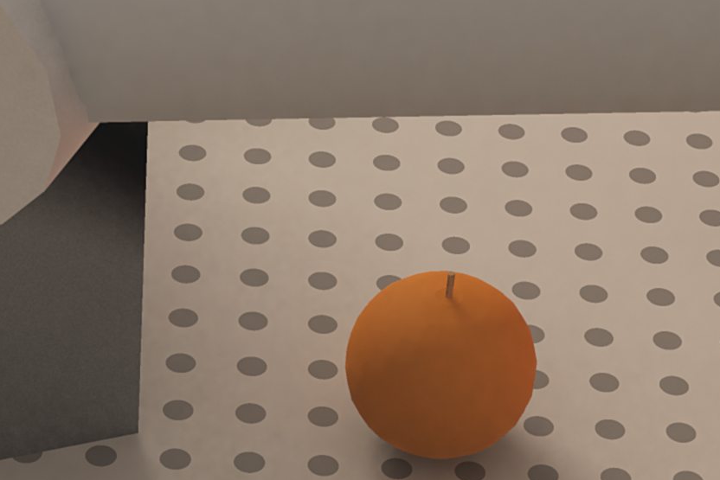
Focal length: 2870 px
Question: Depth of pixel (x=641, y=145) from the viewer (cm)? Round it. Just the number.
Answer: 118

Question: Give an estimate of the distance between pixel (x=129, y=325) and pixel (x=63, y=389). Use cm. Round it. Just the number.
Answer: 3

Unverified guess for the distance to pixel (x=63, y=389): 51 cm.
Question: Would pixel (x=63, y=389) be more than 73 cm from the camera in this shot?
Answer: yes

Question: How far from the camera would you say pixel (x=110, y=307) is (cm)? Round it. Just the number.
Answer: 98

